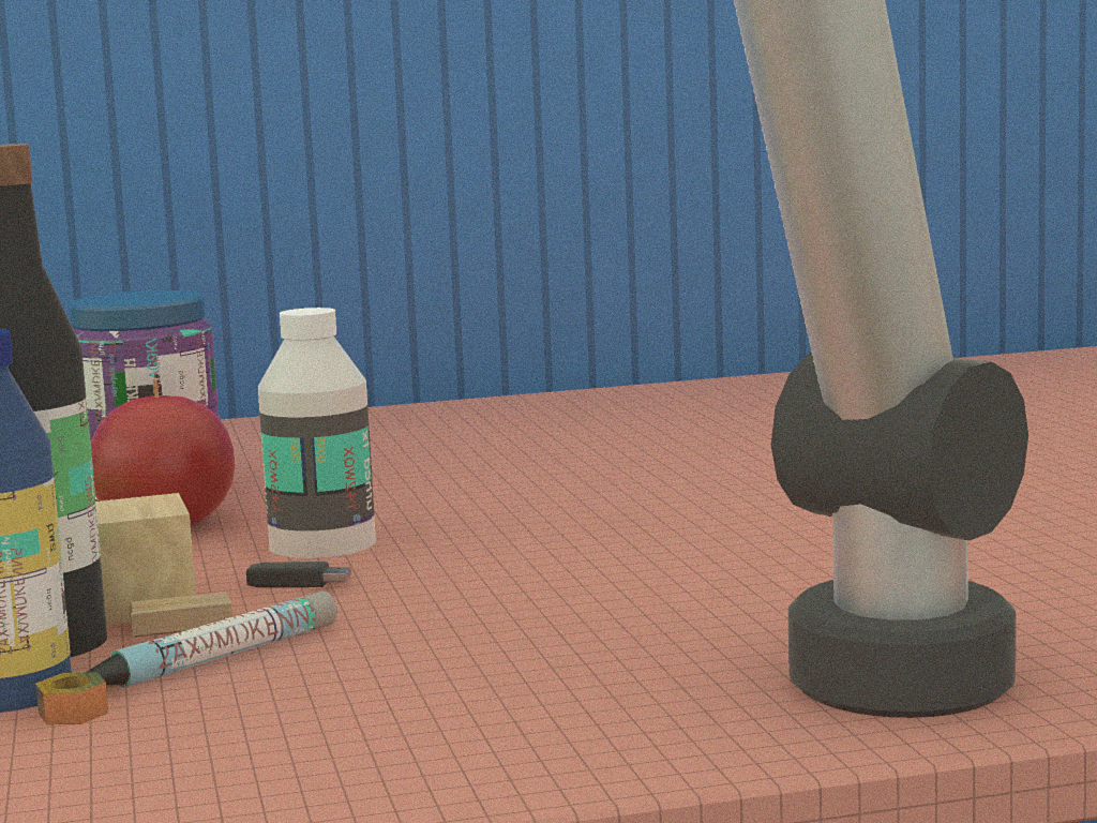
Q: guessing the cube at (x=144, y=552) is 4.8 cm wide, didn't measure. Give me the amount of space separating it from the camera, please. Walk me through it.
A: Actual size ≈ 4.3 cm
Edges: (101, 562), (192, 554)
Size in pixels = √((192 − 101)² + (562 − 554)²) = 91 px
Focal length ≈ 1880 px
Distance from the camera = focal length × actual size / size in pixels = 1880 × 4.3 / 91 = 88.8 cm
